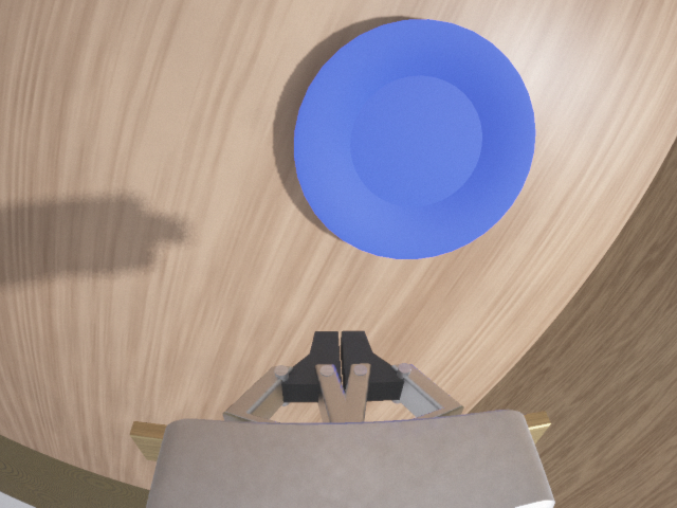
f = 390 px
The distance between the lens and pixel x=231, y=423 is 90 millimeters.
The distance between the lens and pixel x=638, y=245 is 524 millimeters.
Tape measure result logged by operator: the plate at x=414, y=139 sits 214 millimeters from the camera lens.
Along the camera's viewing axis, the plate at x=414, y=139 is 214 millimeters out.
